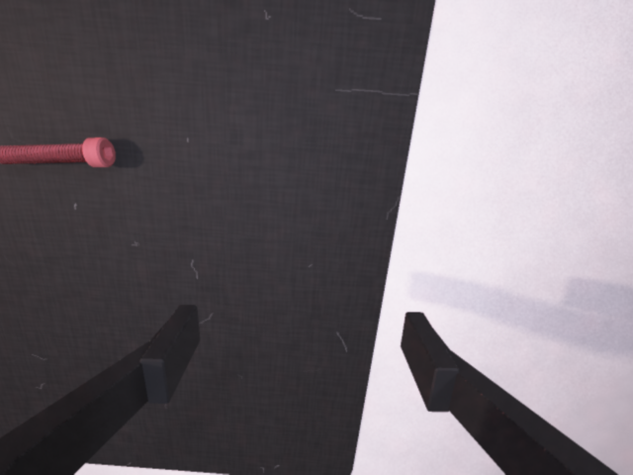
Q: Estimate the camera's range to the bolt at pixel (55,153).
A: 16.4 centimetres.
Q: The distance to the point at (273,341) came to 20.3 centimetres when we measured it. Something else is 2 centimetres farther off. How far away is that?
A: 22.3 centimetres.
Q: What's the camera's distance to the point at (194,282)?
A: 18.8 centimetres.
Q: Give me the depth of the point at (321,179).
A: 16.7 centimetres.
